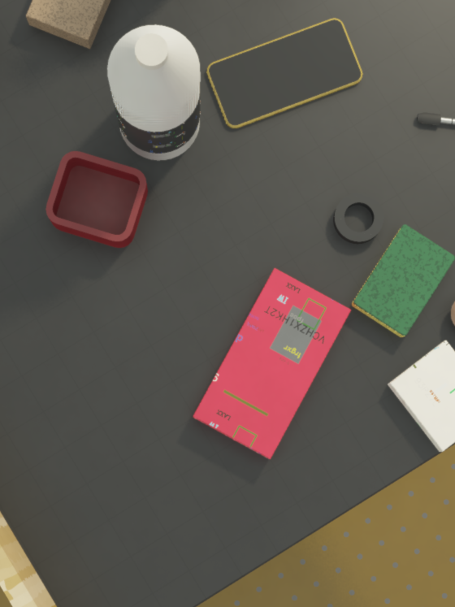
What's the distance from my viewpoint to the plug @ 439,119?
1.81 m

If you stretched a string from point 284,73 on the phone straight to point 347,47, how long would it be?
0.07 m

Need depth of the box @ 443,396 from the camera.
1.77 m

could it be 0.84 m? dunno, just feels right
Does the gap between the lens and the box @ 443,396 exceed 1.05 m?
yes

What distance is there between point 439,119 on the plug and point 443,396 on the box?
0.3 m

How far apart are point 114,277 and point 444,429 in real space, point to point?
0.38 m

